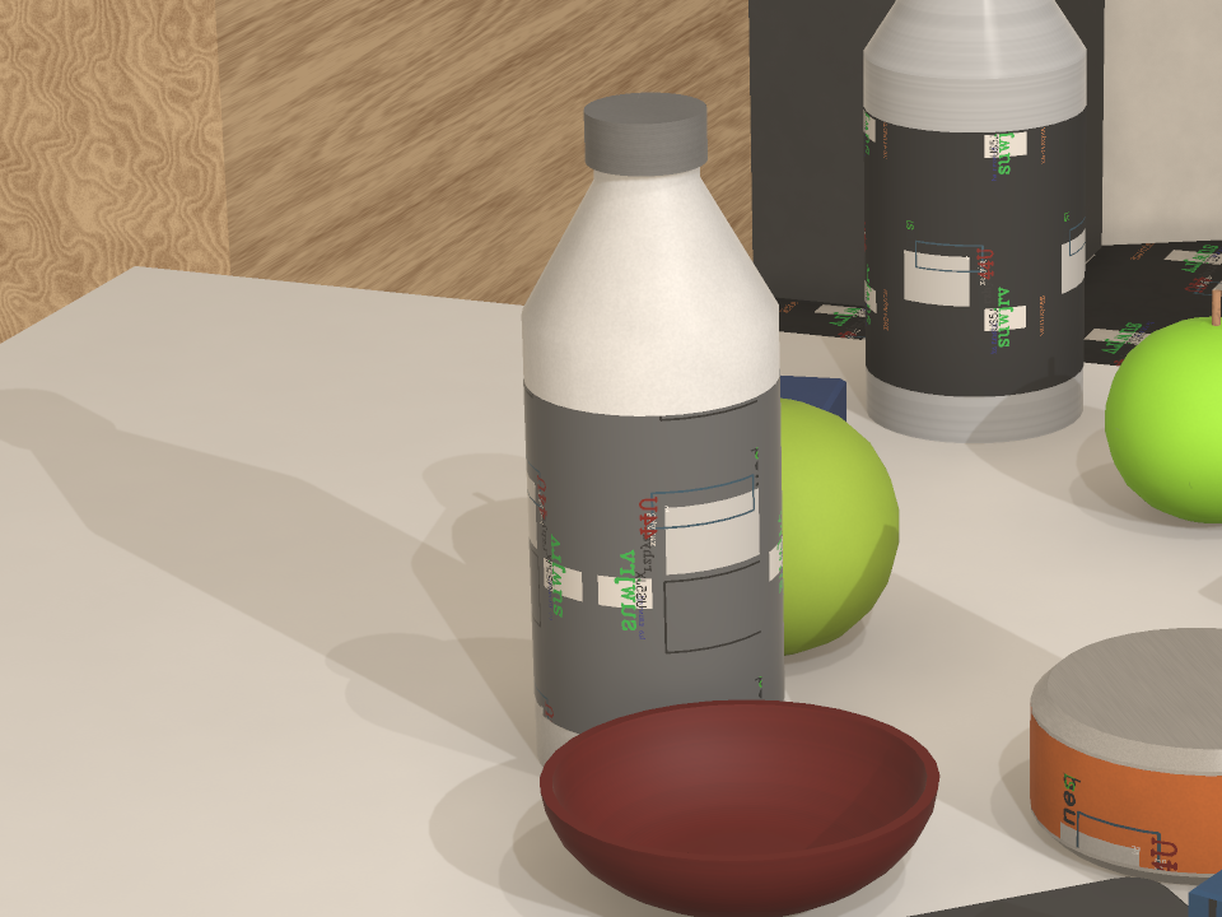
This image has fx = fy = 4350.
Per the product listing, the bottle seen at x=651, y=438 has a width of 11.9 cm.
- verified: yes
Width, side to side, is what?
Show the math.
Physical size = 11.9 cm, as given
There's nothing to calculate: the width is 11.9 cm.
